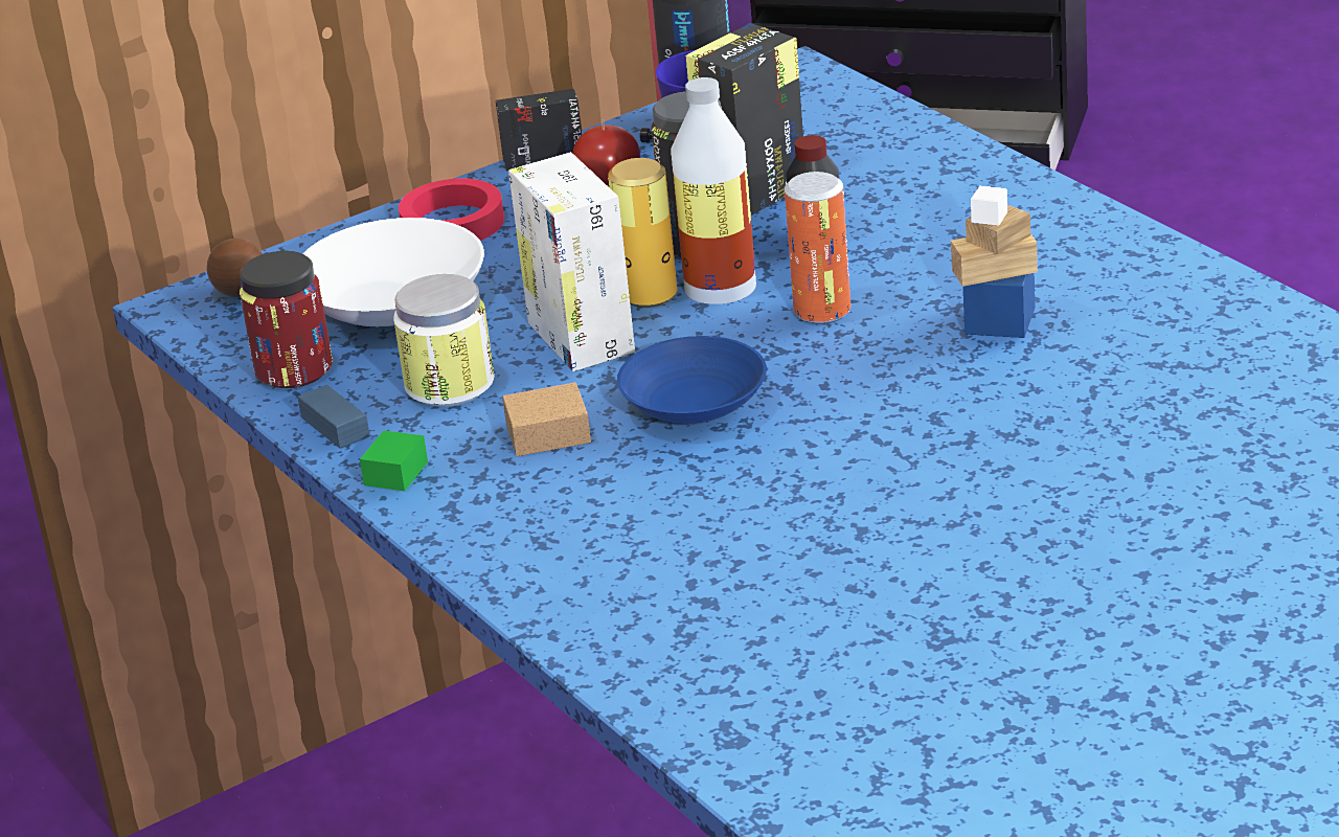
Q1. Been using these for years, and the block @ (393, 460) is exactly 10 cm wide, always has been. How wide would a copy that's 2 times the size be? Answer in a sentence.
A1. It works out to 20 cm.

